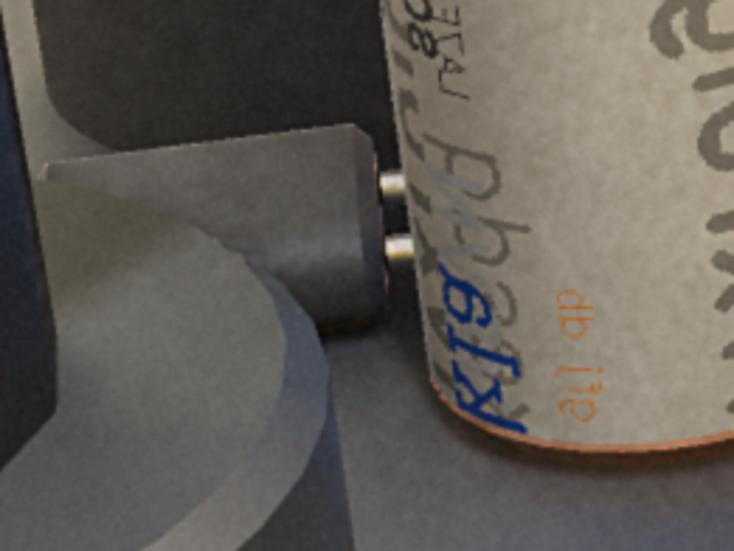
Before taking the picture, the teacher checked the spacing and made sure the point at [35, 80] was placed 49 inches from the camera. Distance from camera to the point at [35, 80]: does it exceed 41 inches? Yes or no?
yes

